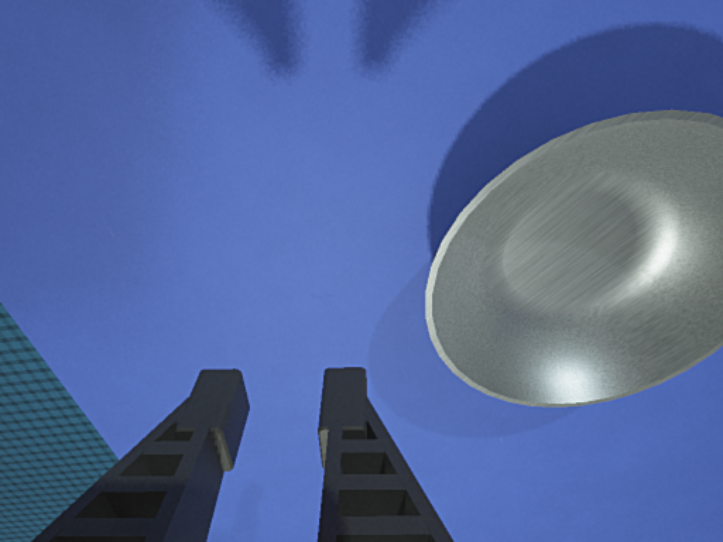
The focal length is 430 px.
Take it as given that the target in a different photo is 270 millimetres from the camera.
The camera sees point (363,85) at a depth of 176 millimetres.
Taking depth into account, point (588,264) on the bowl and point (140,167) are 220 millimetres apart.
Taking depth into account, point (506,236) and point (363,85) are 98 millimetres apart.
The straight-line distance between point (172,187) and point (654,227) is 229 millimetres.
